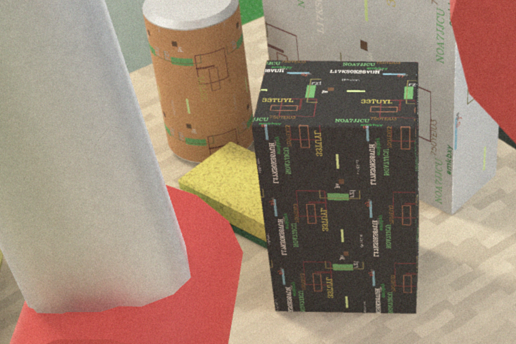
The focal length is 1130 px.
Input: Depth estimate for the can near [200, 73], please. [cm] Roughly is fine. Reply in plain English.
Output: Maybe 79 centimetres.
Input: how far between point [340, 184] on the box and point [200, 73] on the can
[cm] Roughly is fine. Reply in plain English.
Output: Somewhere around 19 centimetres.
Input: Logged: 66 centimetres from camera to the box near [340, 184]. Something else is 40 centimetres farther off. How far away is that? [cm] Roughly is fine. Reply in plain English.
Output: It works out to 106 centimetres.
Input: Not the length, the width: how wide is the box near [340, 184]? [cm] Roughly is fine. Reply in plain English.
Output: 9 centimetres wide.
